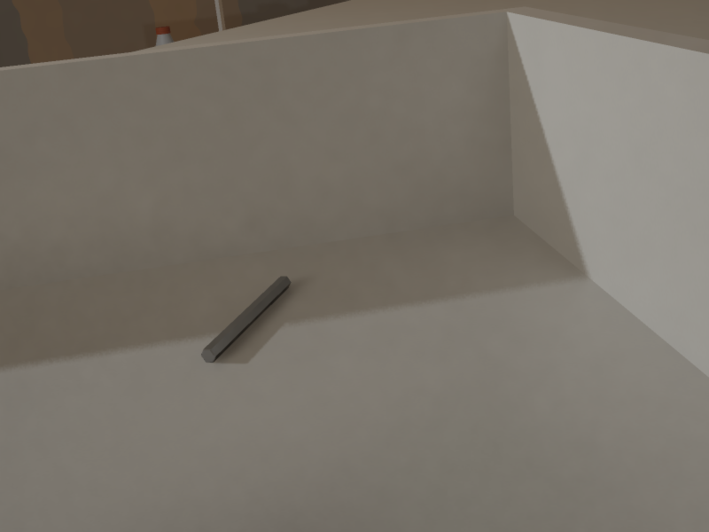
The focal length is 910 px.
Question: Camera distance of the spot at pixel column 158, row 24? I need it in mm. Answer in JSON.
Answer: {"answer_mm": 3430}

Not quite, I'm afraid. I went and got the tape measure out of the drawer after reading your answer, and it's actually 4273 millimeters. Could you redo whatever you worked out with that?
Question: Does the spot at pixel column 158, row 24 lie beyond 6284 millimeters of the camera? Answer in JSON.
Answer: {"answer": false}

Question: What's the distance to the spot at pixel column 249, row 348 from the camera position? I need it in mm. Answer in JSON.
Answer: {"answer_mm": 305}

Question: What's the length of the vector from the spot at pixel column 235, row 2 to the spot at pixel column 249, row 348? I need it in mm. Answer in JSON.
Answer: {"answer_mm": 4209}

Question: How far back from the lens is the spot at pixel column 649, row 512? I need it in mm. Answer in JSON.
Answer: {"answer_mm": 203}

